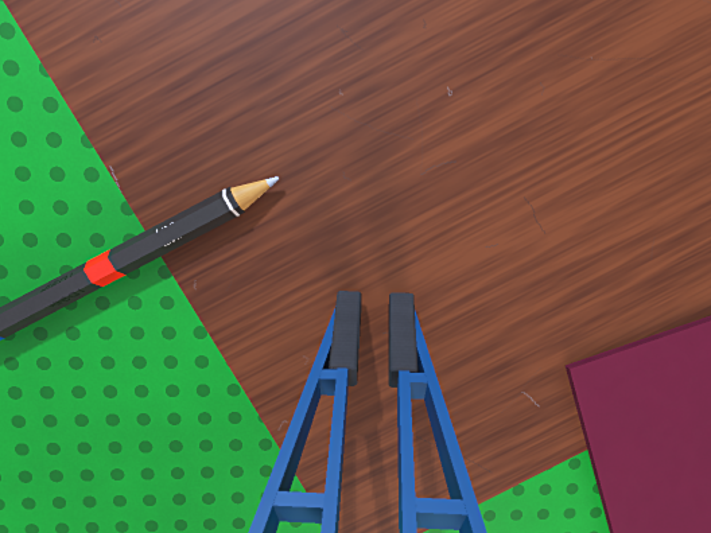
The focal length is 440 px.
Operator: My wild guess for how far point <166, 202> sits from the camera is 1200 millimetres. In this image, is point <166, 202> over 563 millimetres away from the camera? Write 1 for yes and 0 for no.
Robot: 0
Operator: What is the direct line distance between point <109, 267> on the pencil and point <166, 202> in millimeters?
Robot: 25
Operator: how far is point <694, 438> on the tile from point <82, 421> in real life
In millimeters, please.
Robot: 210
